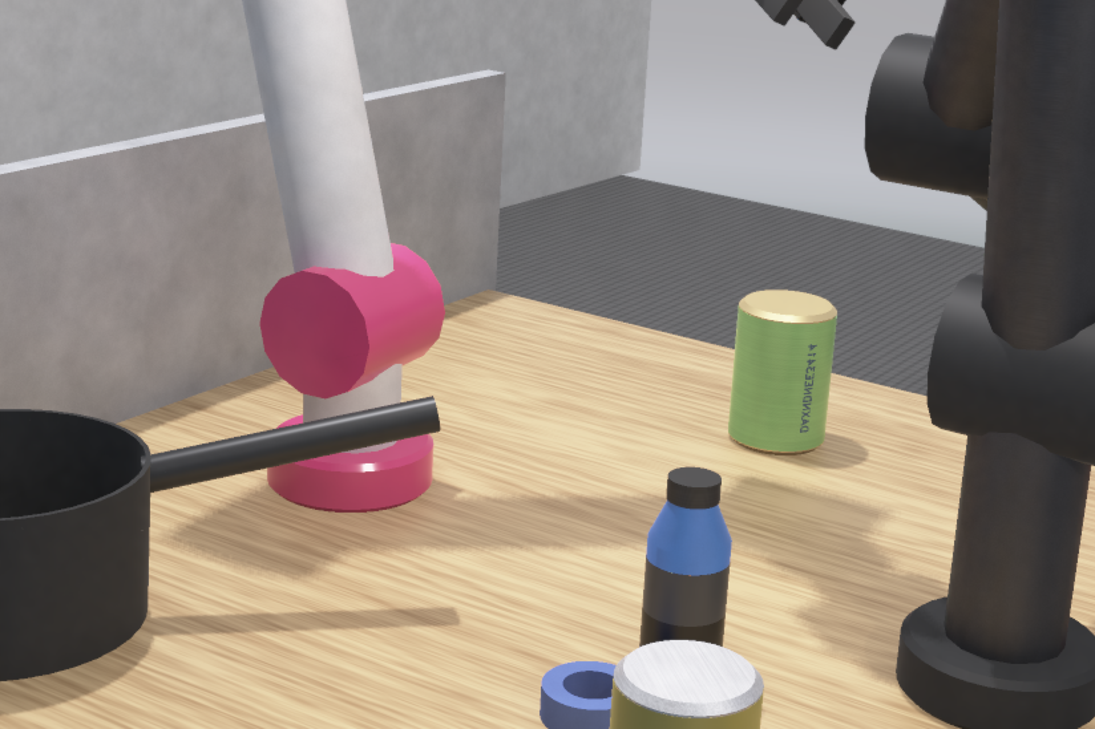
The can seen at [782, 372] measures 71 millimetres across.
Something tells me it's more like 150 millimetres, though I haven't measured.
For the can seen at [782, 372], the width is 71 millimetres.
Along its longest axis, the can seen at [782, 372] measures 124 millimetres.
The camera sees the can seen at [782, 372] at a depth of 1410 millimetres.
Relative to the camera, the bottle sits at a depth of 1048 millimetres.
